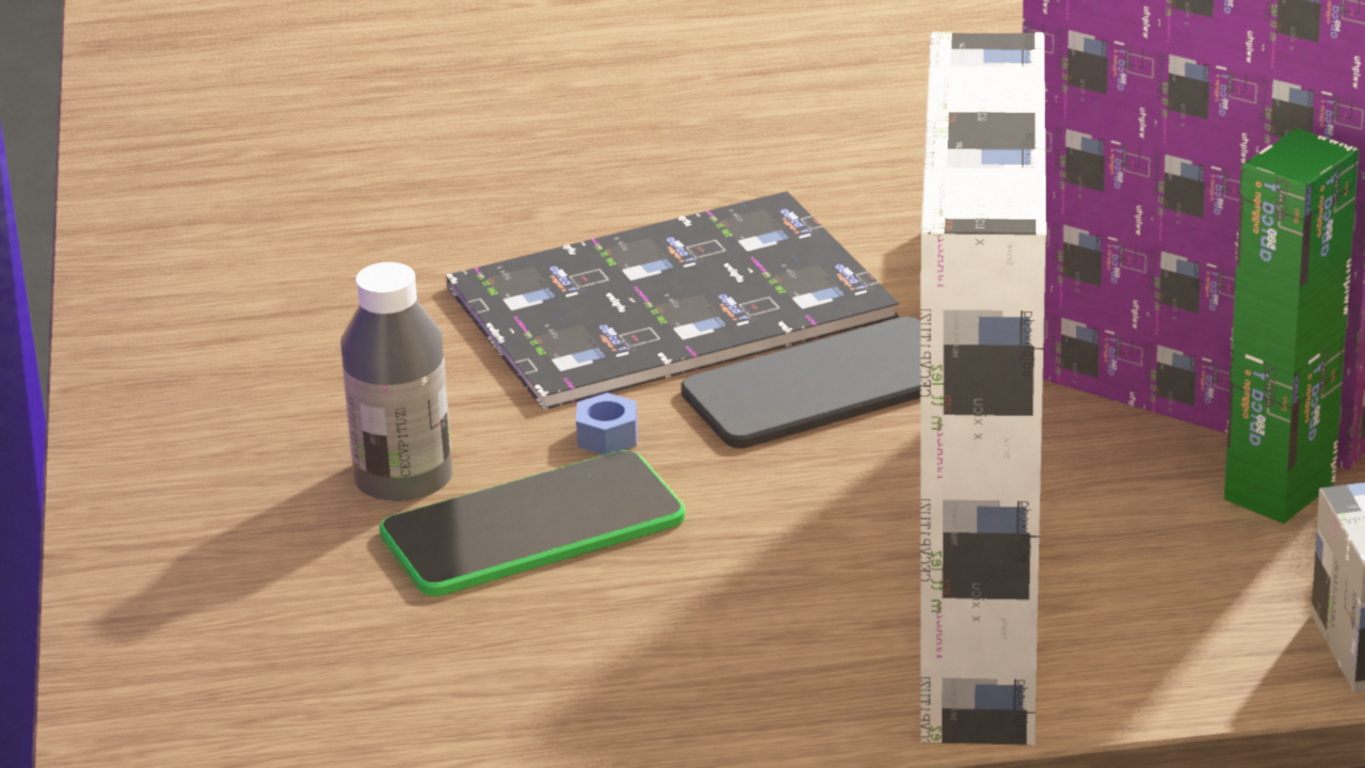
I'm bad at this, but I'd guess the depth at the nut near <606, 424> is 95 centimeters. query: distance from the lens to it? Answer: 194 centimeters
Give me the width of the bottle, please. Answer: 5 centimeters
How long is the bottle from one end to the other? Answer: 13 centimeters
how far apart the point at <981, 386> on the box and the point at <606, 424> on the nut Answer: 37 centimeters
